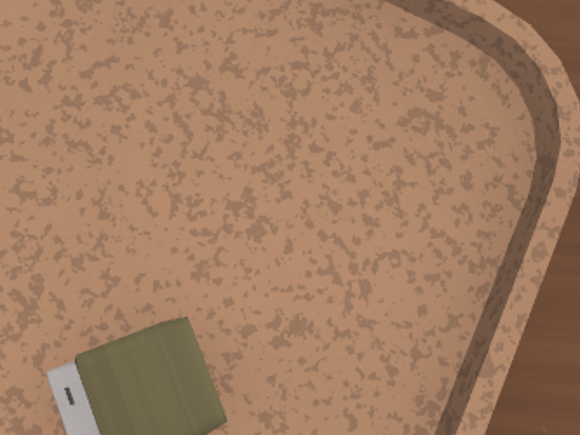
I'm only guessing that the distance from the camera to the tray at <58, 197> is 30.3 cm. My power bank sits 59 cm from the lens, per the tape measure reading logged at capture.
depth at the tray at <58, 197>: 17.7 cm
